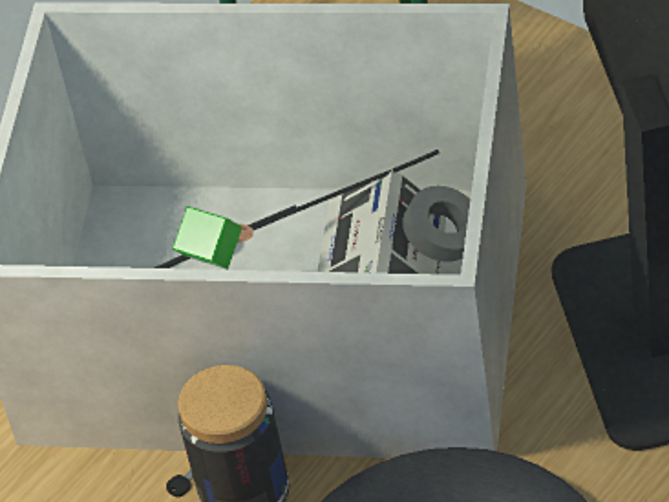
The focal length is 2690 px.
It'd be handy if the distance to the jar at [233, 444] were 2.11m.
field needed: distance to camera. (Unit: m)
2.07
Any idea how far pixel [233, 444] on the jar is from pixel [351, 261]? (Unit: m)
0.22
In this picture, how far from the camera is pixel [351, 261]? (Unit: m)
2.21
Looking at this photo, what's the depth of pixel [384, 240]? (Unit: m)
2.2
